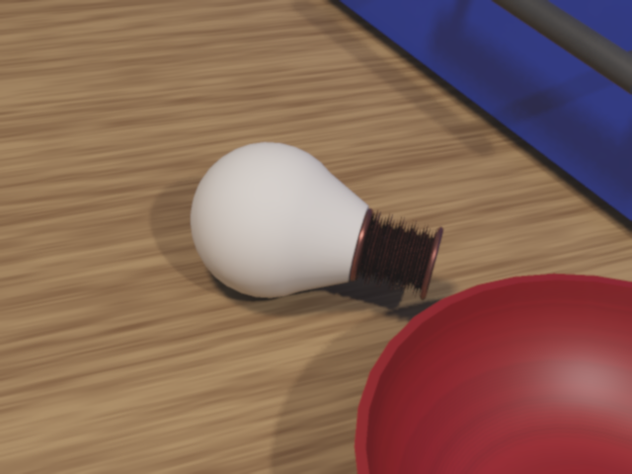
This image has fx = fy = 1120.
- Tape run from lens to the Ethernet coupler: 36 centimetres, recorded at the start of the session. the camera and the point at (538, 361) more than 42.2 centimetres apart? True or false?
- false
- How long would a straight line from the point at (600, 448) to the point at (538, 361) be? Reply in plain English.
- Just about 3.2 centimetres.
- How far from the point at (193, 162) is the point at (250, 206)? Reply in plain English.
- Close to 9.3 centimetres.
